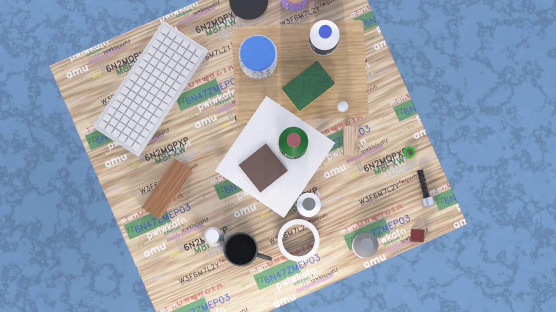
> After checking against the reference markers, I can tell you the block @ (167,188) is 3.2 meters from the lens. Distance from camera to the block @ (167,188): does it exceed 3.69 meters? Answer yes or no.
no
